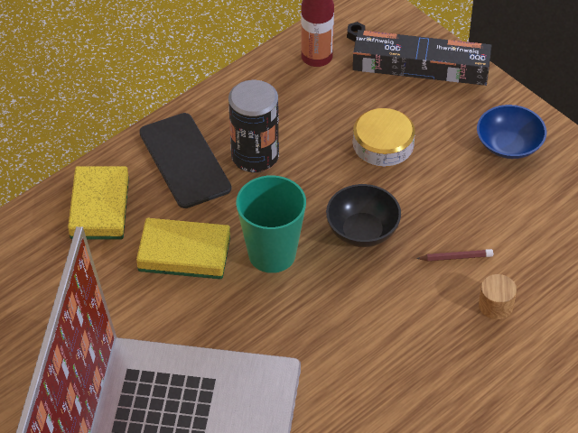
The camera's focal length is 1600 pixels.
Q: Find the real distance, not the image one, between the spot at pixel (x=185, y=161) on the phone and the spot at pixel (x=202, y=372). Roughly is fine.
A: 0.4 metres
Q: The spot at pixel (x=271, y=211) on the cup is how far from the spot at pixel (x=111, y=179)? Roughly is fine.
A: 0.2 metres
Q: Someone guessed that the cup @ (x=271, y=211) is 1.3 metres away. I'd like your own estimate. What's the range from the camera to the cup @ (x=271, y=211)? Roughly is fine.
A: 2.1 metres
